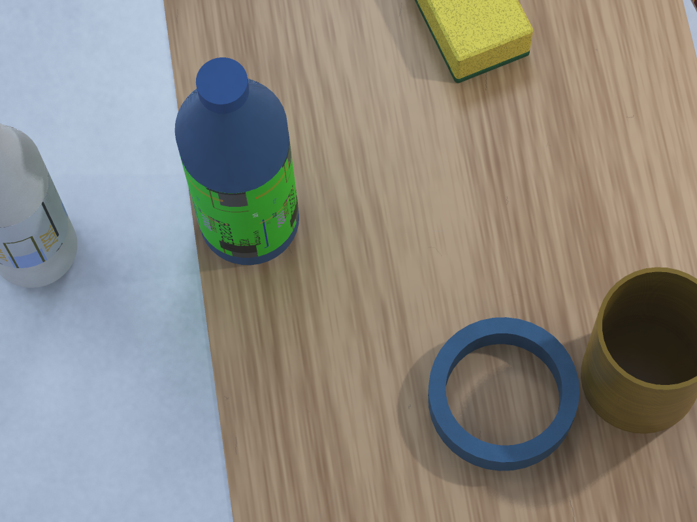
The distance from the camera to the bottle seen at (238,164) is 111.2 centimetres.
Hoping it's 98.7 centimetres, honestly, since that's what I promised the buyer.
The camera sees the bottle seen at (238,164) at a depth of 111.2 centimetres.
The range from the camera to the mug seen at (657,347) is 123.2 centimetres.
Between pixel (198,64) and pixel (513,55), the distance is 22.3 centimetres.
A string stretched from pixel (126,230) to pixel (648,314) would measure 36.1 centimetres.
